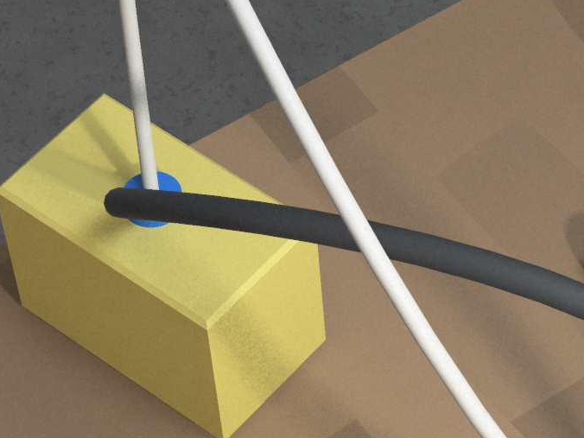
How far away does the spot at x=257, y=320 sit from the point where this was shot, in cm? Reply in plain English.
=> Approximately 90.1 centimeters.
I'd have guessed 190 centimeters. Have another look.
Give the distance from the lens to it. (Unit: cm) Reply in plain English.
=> Around 90.1 centimeters.
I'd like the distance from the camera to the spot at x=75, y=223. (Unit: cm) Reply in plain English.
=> About 90.5 centimeters from the camera.
